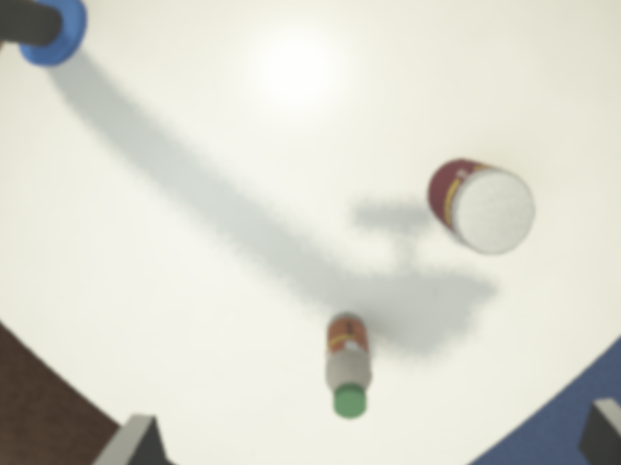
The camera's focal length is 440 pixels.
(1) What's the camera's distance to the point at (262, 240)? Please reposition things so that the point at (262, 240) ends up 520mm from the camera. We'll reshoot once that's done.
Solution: 465mm.
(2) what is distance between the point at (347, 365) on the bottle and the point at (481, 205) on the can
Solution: 178mm.
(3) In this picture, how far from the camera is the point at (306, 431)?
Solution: 521mm.
